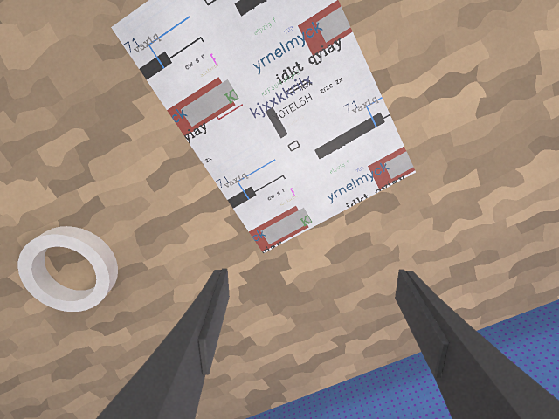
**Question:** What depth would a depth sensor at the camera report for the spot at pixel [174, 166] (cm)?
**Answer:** 38.9 centimetres

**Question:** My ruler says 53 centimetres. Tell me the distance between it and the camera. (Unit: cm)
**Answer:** 53 centimetres

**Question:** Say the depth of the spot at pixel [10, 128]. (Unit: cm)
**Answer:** 50.6 centimetres

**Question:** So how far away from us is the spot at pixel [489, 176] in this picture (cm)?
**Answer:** 54.5 centimetres

